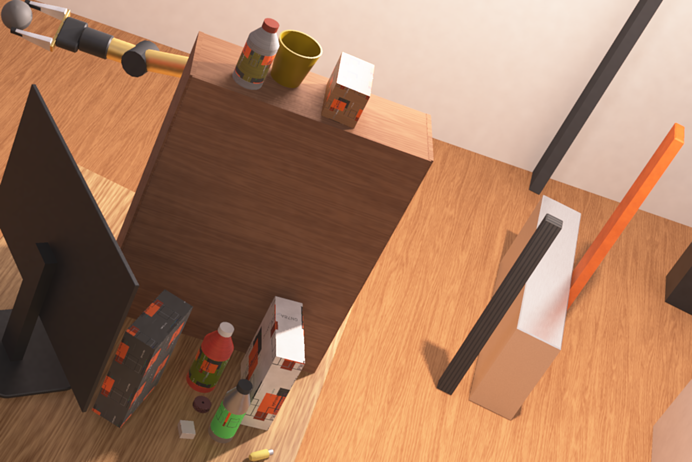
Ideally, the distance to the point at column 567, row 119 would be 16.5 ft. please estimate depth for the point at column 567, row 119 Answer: Approx. 17.7 ft
